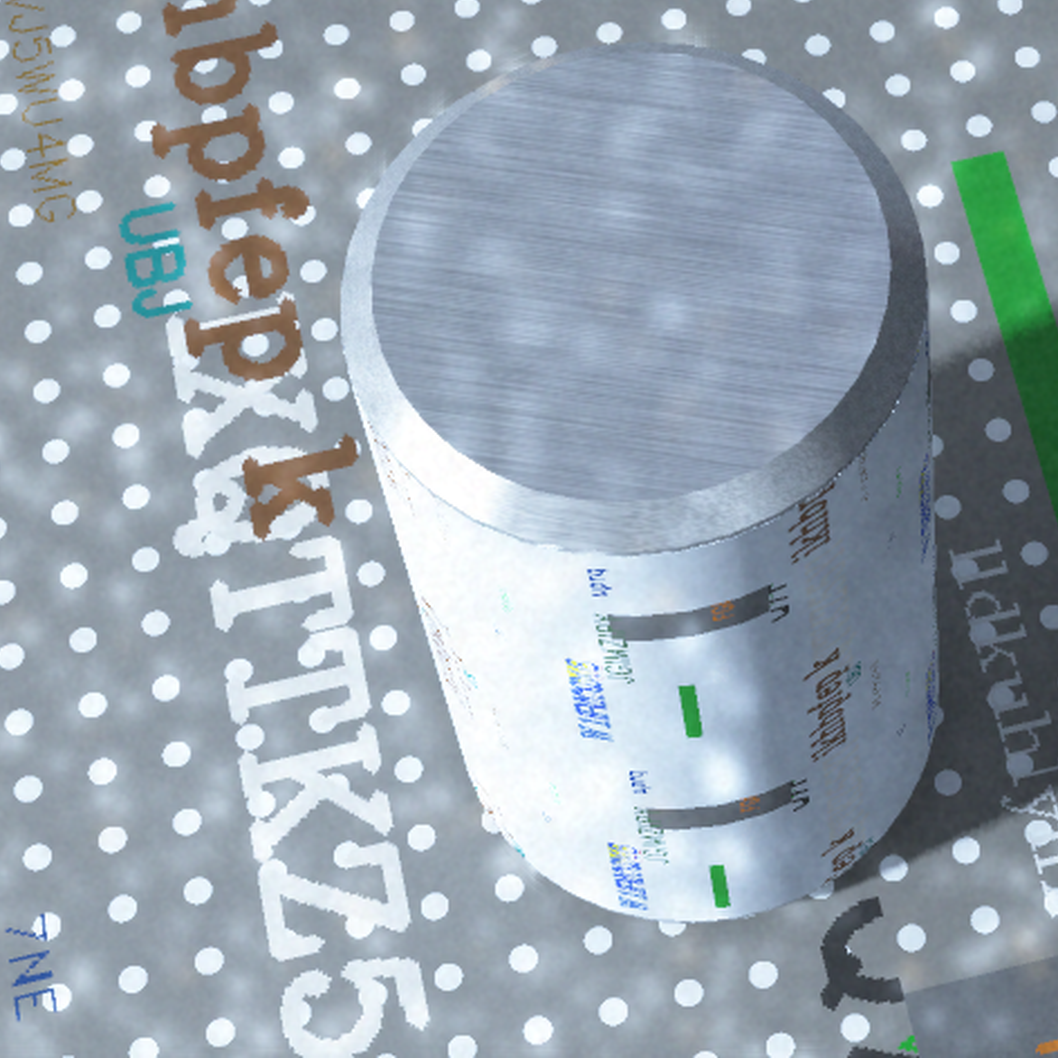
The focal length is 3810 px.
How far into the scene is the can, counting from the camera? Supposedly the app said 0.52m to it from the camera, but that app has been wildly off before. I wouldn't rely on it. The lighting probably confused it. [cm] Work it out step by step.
True span ≈ 6.3 cm
Endpoints: (383, 490), (930, 476)
Span in pixels = sqrt((930 - 383)^2 + (490 - 476)^2) = 547 px
Distance = focal length * true span / span in pixels = 3810 * 6.3 / 547 = 43.9 cm
